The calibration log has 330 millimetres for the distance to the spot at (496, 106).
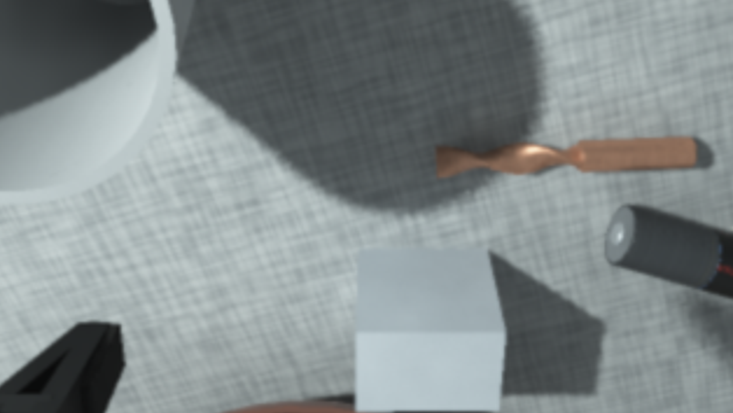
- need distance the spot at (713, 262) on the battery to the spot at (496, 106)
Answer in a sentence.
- A straight line from the spot at (713, 262) on the battery to the spot at (496, 106) would be 108 millimetres long.
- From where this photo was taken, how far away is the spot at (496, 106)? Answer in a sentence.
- Measured from the camera, the spot at (496, 106) is 330 millimetres away.
